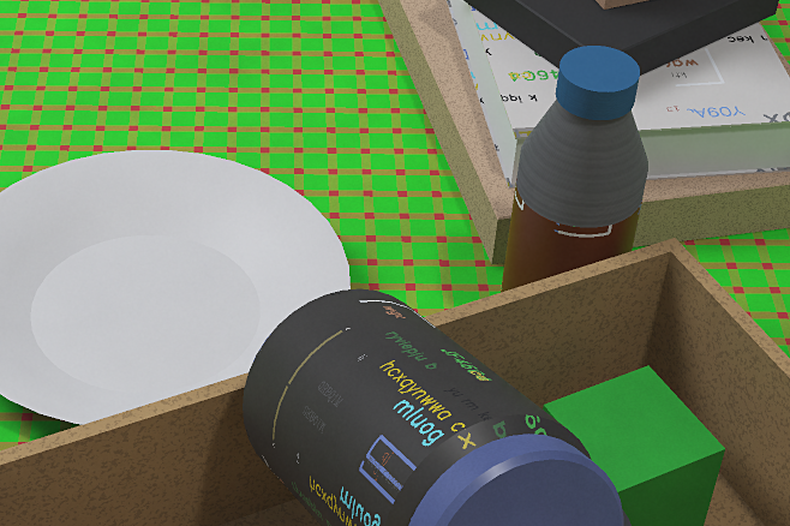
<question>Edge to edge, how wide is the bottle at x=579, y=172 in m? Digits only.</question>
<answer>0.049</answer>
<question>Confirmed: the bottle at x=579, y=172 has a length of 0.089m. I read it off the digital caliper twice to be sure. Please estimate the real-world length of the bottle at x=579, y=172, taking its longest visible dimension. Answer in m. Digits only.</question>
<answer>0.089</answer>
